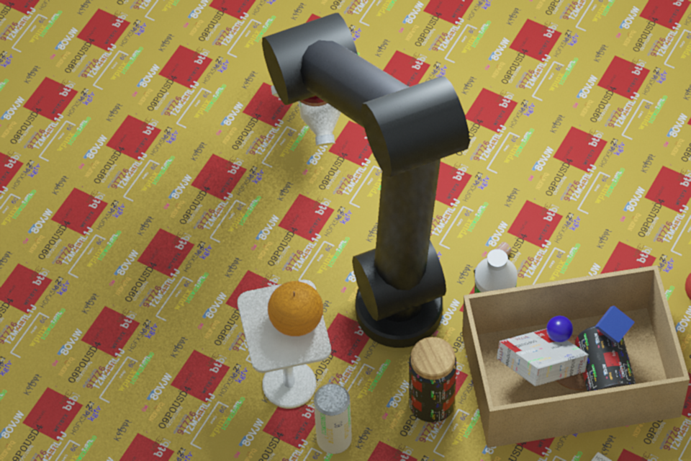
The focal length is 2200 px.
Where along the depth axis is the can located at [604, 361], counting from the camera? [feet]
~10.9 ft.
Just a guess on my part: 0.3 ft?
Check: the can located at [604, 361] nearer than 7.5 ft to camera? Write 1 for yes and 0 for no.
0
